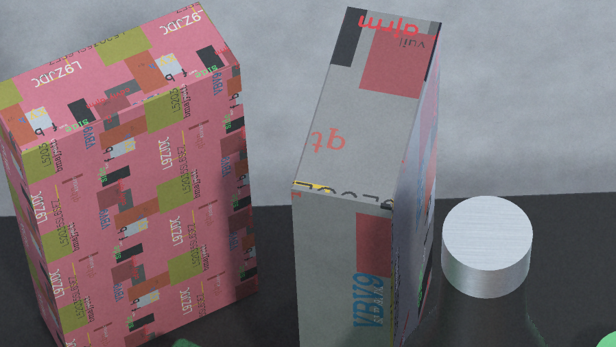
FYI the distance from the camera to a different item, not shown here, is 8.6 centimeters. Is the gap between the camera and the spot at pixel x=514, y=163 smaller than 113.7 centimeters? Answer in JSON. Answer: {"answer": false}
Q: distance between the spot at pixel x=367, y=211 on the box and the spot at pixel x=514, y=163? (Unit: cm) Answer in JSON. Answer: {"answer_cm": 75}
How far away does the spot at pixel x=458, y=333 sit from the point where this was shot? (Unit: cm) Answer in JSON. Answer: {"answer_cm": 69.6}
